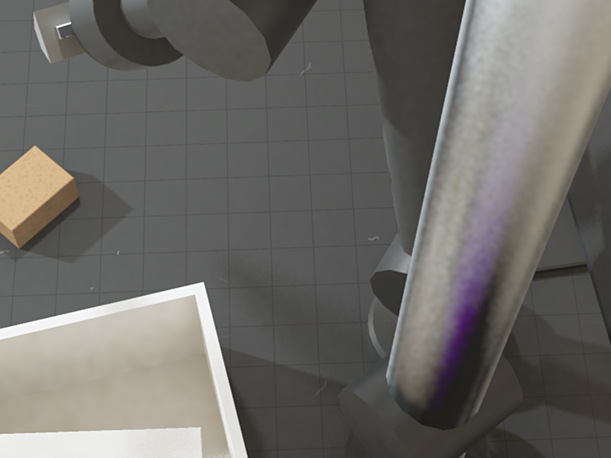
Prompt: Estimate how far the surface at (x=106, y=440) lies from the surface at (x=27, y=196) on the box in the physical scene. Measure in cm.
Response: ~27.6 centimeters

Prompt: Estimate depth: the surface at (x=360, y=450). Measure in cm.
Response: Maybe 110.5 centimeters.

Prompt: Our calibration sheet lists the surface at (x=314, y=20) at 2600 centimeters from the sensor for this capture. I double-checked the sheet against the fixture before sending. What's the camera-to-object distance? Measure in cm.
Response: It looks closer to 136.6 centimeters, so I'd double-check that 2600 centimeters.

